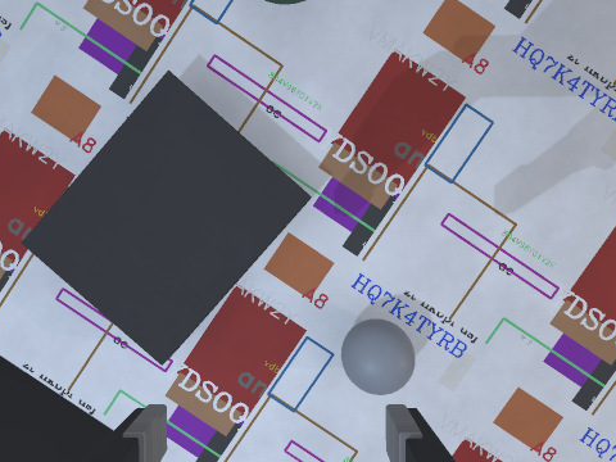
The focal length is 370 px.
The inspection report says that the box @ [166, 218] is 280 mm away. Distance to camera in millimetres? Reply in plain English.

I'll go with the given 280 mm.

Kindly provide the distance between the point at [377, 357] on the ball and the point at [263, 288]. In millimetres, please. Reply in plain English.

111 mm

